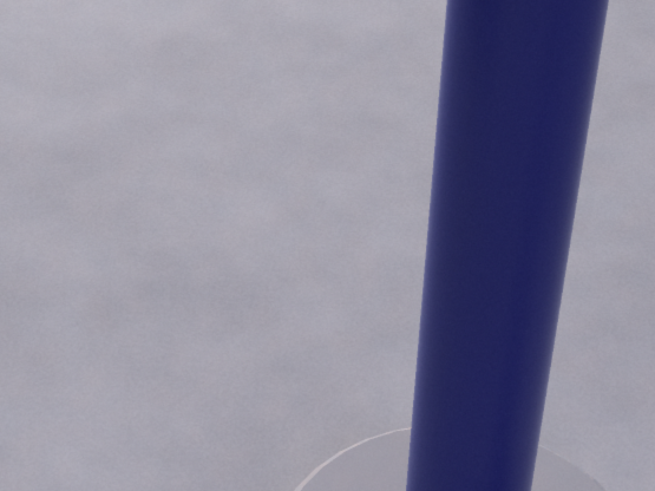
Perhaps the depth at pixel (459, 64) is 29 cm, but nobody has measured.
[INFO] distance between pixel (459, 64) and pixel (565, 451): 16 cm
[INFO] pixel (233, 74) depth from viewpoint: 51 cm
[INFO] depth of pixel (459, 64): 27 cm
